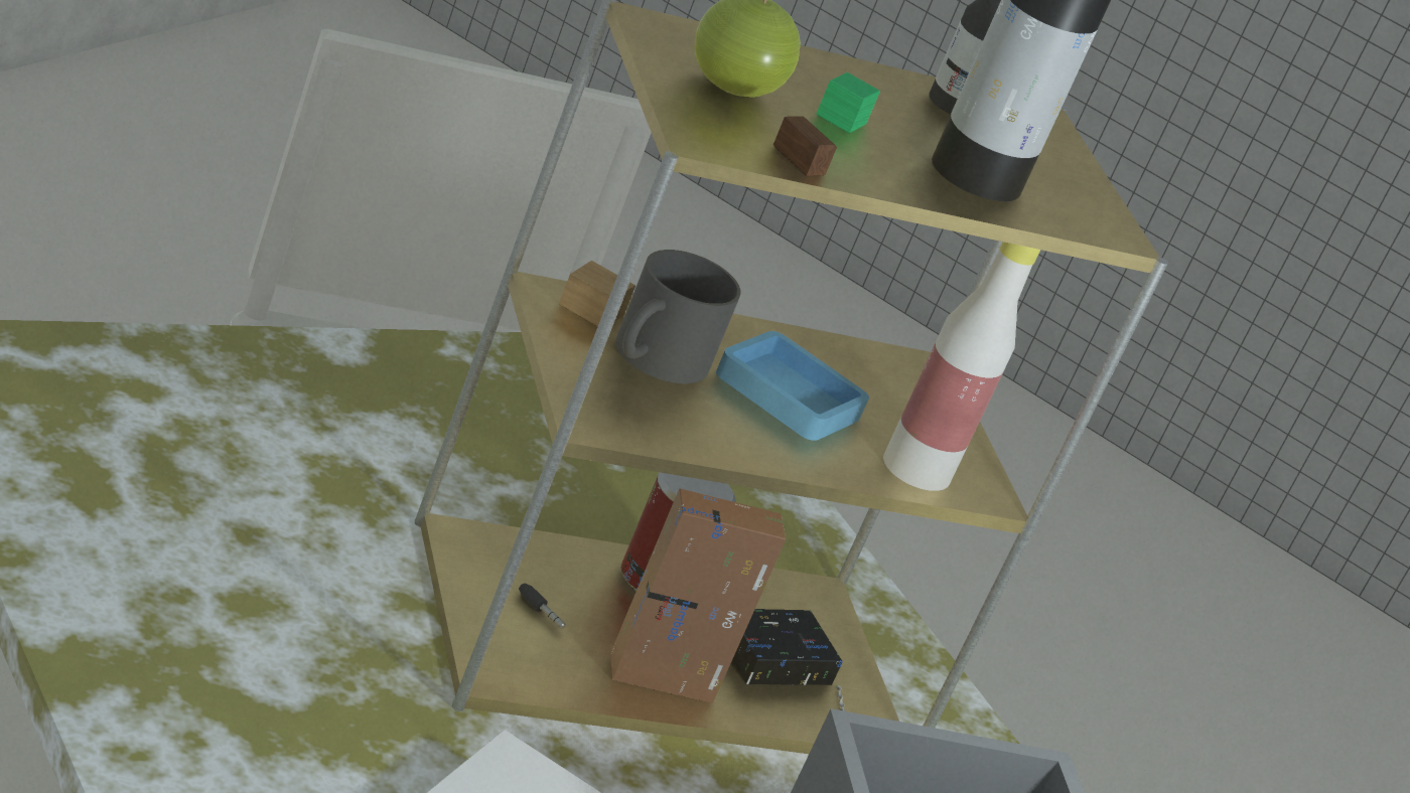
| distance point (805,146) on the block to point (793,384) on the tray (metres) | 0.33 |
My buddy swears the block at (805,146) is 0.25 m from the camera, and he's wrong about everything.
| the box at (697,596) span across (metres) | 0.1 |
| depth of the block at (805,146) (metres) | 2.03 |
